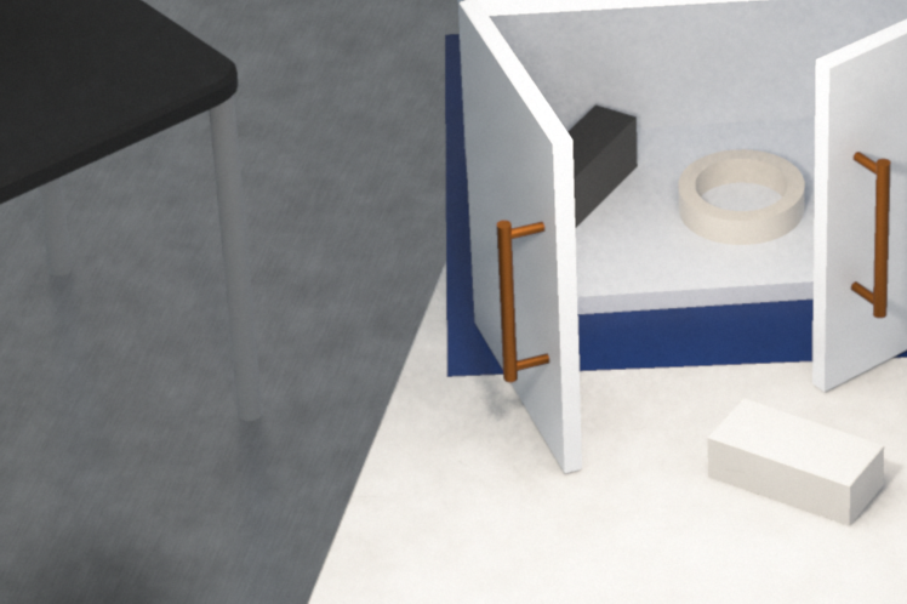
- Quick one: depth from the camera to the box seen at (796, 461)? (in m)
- Approximately 2.84 m.
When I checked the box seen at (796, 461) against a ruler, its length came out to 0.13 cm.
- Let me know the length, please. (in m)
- I think there's been a mix-up: it looks like 0.13 m, not 0.13 cm.
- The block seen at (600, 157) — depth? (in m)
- Approximately 3.13 m.
